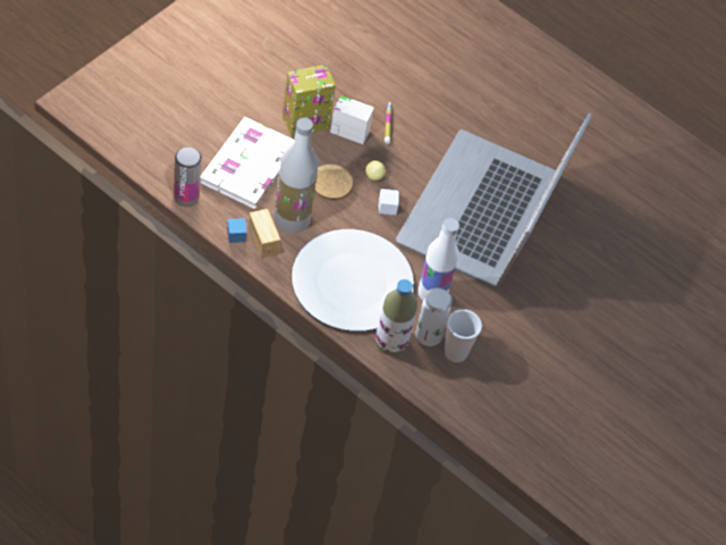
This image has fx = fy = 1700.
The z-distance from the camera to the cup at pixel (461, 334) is 3.33 meters.
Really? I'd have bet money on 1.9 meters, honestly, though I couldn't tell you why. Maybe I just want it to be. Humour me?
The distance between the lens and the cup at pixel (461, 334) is 3.33 meters.
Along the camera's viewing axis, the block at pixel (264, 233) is 3.39 meters out.
